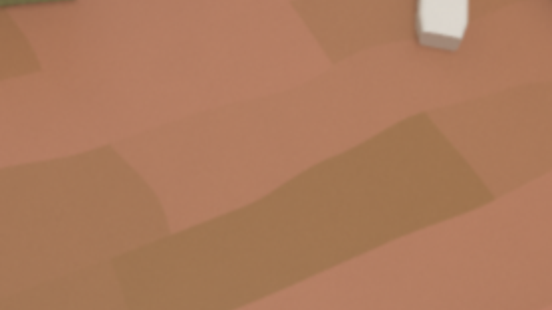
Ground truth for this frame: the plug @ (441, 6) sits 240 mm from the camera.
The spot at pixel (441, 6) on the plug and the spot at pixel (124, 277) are 126 mm apart.
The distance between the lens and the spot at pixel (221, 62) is 230 mm.
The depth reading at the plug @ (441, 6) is 240 mm.
